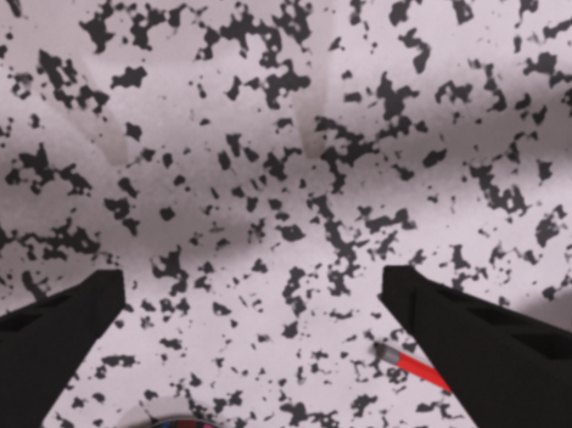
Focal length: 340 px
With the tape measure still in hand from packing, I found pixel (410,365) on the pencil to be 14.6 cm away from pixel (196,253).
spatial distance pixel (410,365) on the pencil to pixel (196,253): 14.6 cm
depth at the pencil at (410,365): 21.9 cm
